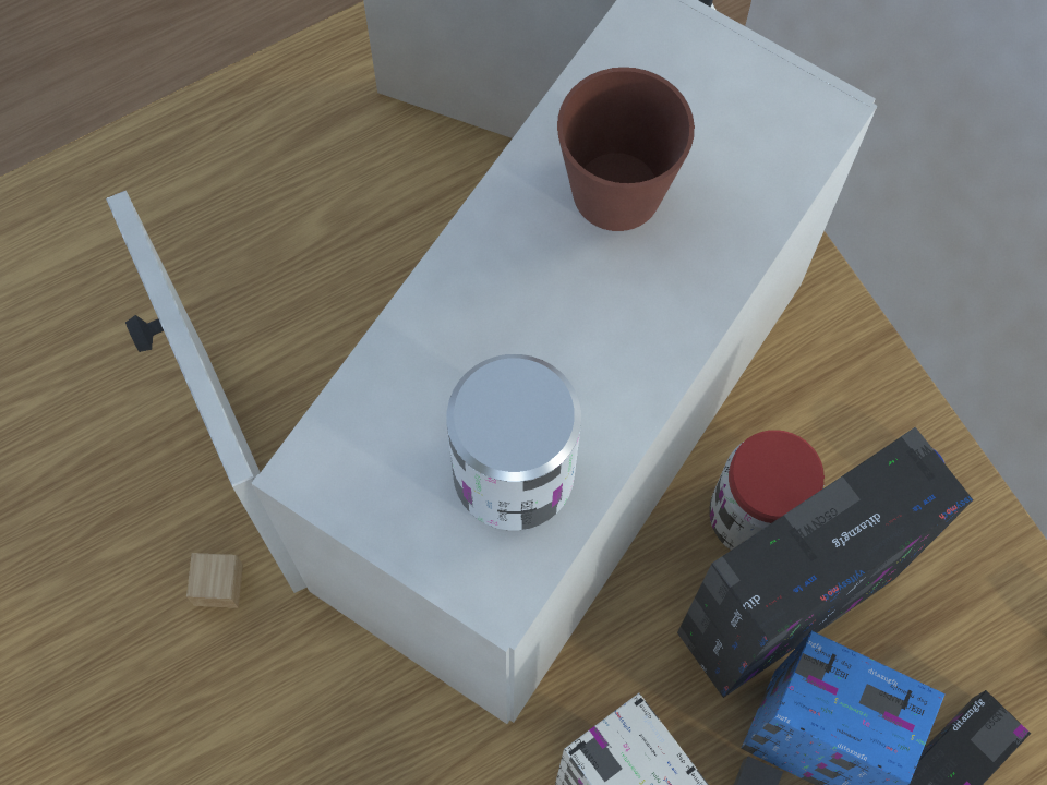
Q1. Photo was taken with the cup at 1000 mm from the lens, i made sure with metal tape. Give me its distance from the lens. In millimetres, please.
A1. No need to estimate: it's 1000 mm.

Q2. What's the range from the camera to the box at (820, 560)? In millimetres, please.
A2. Depth: 988 mm.

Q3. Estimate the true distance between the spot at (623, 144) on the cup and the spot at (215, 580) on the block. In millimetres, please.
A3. Straight line: 455 mm.

